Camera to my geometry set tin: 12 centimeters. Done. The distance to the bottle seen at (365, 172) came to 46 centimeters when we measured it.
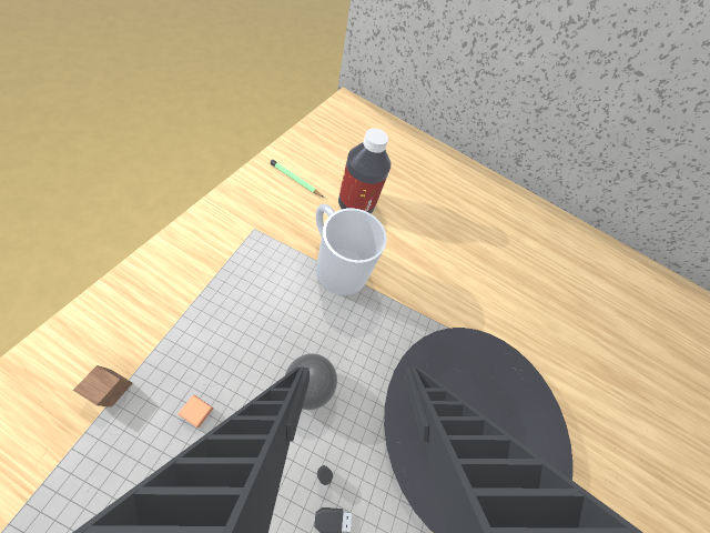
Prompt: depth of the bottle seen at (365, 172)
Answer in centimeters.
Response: 46

